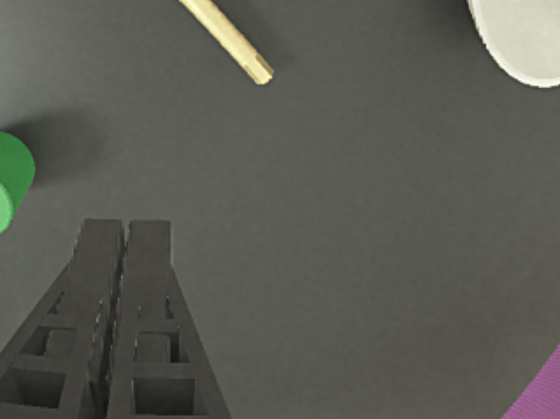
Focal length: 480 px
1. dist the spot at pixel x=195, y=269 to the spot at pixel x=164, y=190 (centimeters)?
4.6 centimeters
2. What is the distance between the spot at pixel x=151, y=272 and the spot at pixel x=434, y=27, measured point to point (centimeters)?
15.6 centimeters
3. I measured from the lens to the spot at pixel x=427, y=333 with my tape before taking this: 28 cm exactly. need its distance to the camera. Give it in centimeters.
28 centimeters
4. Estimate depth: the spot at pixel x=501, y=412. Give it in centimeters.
37.5 centimeters
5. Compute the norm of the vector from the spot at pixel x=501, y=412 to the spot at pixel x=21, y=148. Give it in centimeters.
42.2 centimeters
